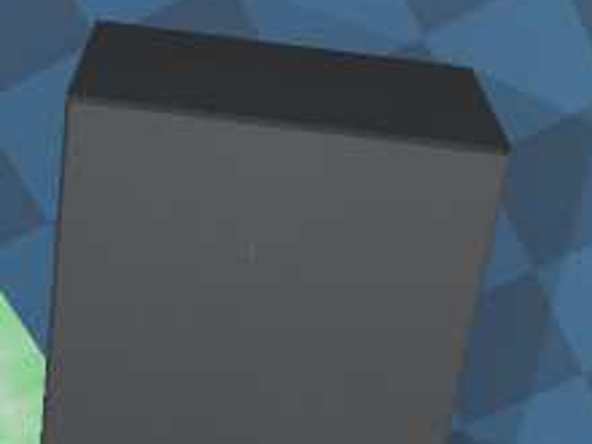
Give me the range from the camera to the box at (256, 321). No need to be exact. 8 inches
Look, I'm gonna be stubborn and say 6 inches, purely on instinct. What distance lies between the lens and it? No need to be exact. 8 inches
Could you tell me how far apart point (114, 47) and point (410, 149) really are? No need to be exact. 2 inches
